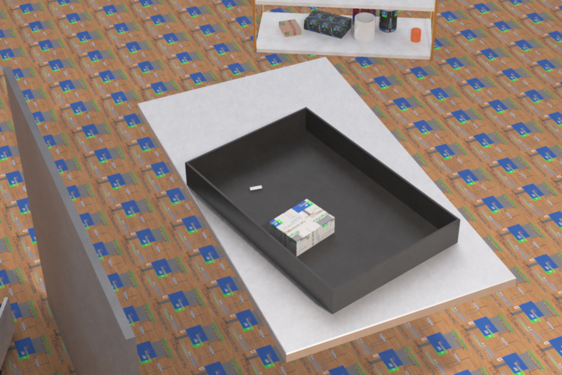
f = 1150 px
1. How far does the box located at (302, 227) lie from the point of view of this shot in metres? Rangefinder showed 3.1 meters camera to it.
3.1
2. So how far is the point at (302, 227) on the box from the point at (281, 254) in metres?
0.12
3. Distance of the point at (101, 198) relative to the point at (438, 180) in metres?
1.32
